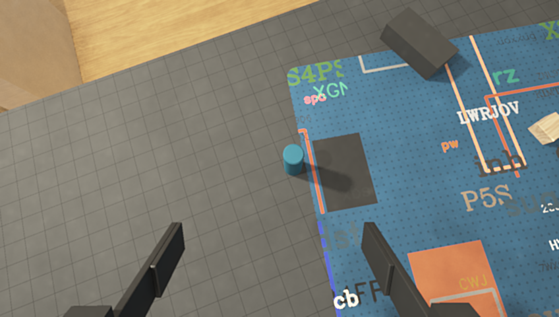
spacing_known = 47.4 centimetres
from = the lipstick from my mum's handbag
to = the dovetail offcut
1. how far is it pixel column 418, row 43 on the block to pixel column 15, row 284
Looks like 56.6 centimetres.
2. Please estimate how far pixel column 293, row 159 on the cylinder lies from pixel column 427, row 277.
Somewhere around 20.2 centimetres.
